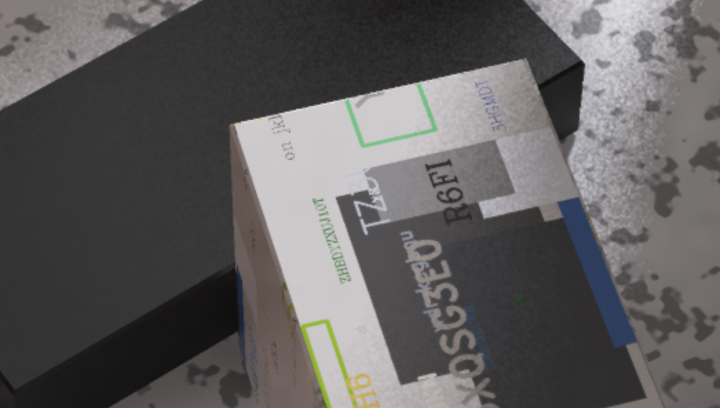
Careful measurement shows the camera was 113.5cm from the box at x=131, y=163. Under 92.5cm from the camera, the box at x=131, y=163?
no
